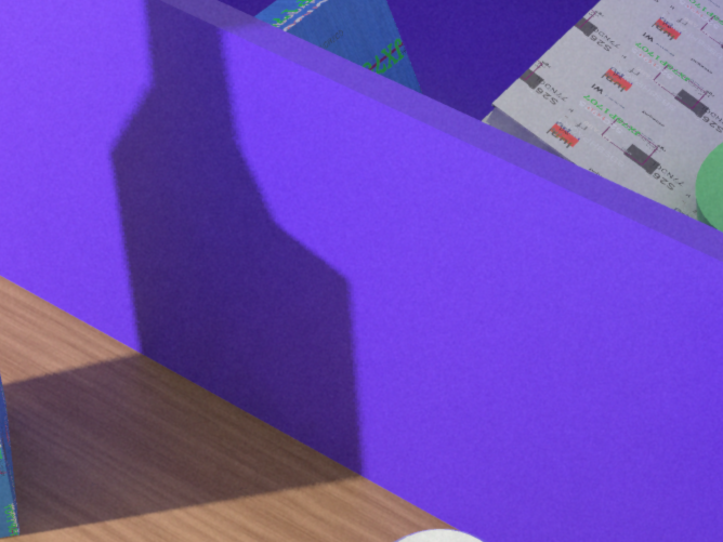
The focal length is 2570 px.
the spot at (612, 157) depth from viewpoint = 1081 millimeters
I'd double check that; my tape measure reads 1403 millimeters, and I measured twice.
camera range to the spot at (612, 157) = 1403 millimeters
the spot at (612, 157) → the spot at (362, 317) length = 164 millimeters
